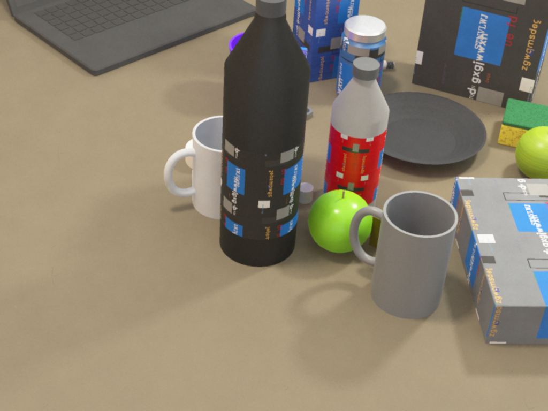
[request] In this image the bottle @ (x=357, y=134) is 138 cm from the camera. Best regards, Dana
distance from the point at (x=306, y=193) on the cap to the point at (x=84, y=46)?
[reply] ~57.8 cm
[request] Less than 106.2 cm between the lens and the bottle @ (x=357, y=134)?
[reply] no
